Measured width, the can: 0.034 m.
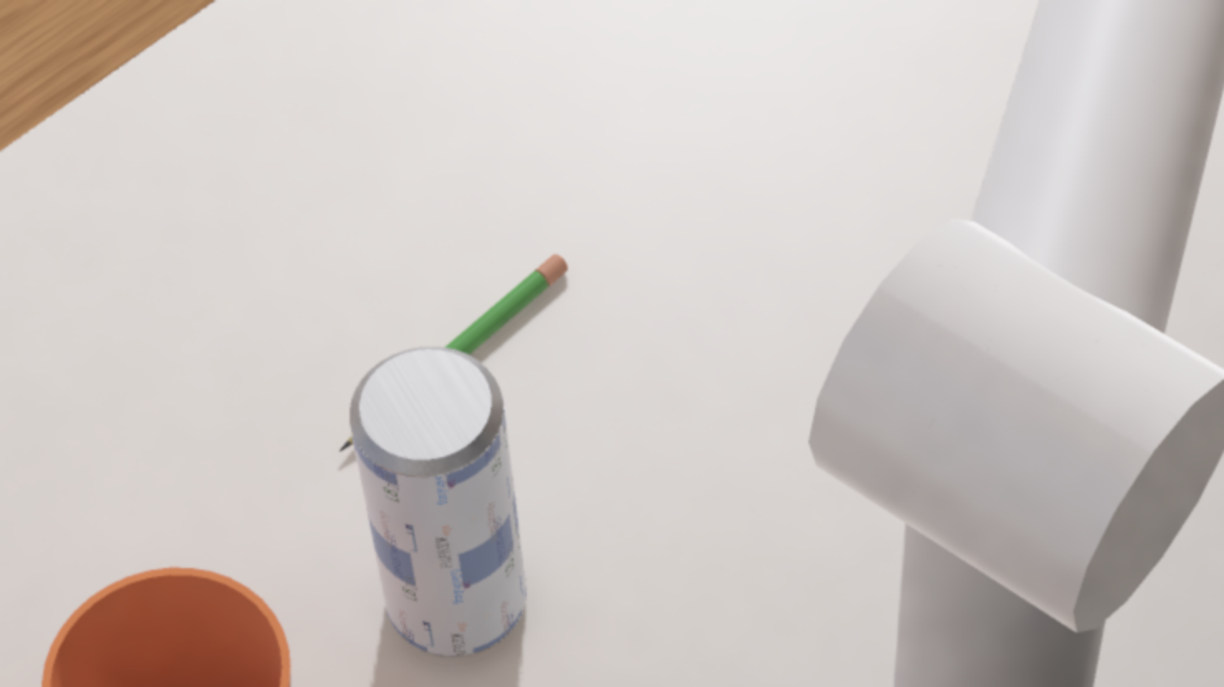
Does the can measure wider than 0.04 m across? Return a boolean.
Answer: False
